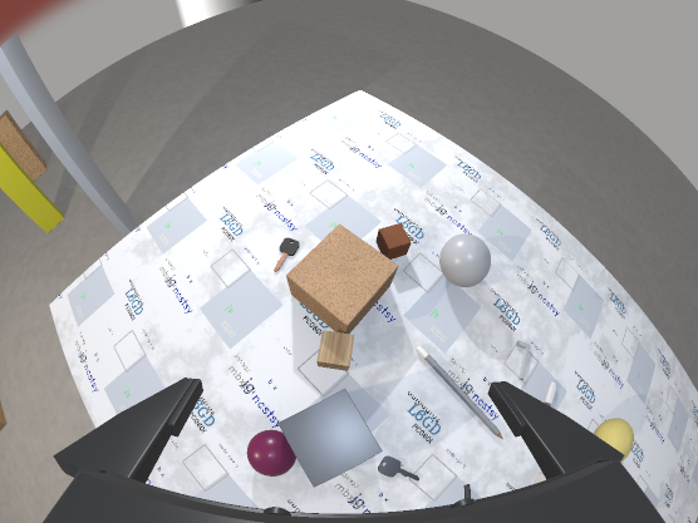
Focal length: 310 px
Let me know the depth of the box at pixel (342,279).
Depth: 27.7 cm.
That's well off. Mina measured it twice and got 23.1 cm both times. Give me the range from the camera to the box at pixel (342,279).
The depth is 23.1 cm.
